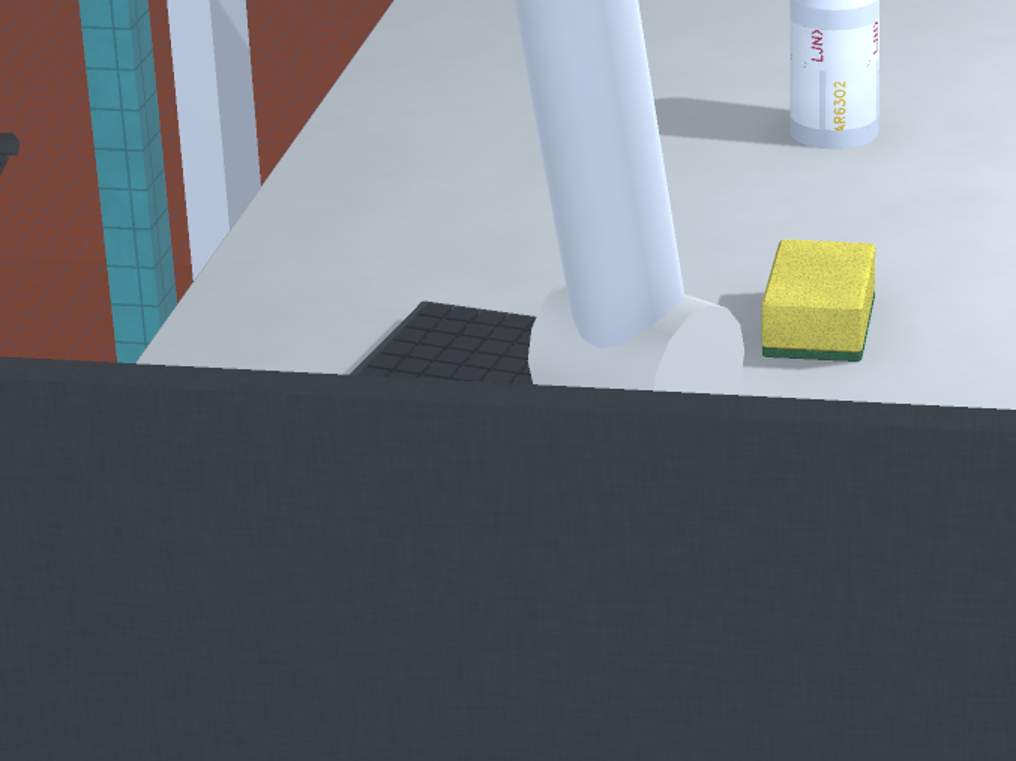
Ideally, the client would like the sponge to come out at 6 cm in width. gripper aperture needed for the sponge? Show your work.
Distance ≈ 181.0 cm
Edge pixels: (763, 297), (872, 302)
Size in pixels = sqrt((872 - 763)^2 + (302 - 297)^2) = 109 px
Focal length ≈ 2890 px
Actual size = distance * size in pixels / focal length = 181.0 * 109 / 2890 = 6.8 cm
